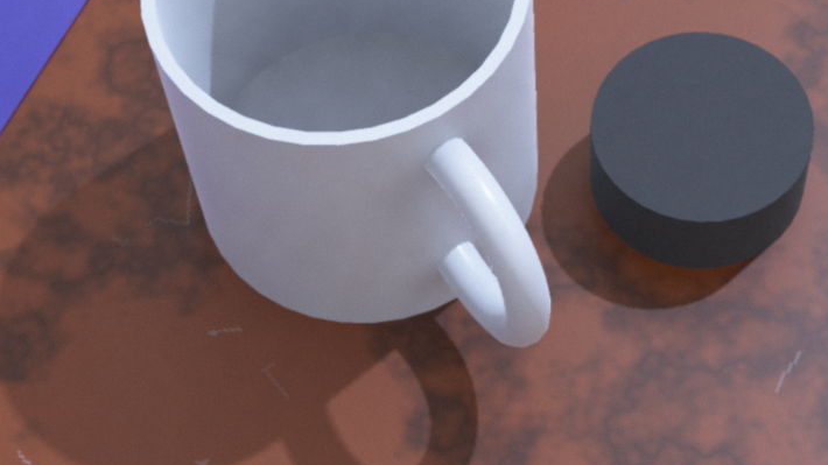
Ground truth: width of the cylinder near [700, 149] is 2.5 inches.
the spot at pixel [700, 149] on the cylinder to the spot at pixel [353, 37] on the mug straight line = 4.8 inches.
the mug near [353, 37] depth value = 25.7 inches.
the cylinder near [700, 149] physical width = 2.5 inches.
